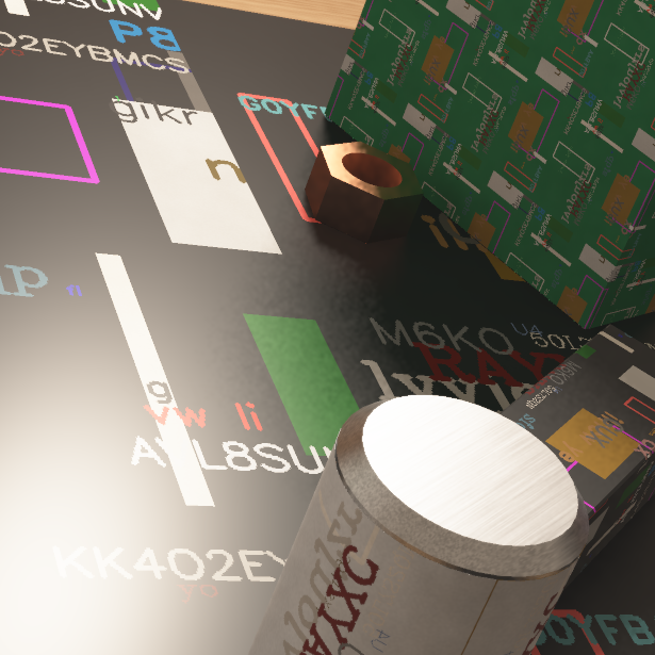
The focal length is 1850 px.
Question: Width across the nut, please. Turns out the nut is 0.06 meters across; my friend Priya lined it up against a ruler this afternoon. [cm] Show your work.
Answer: Actual span = 6.0 cm (as stated)
So the width is 6.0 cm.
